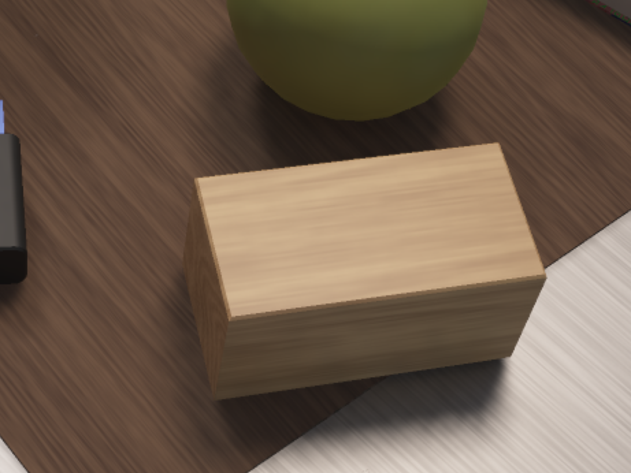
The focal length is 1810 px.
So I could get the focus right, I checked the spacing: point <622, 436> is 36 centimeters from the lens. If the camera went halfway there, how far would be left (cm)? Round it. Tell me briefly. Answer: That comes to 18 centimeters.
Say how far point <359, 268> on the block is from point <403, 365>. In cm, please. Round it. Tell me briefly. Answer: I get 3 centimeters.
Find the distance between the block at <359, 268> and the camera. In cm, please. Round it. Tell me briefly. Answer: The depth is 33 centimeters.
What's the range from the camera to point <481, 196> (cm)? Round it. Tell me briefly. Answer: The camera is 35 centimeters from point <481, 196>.
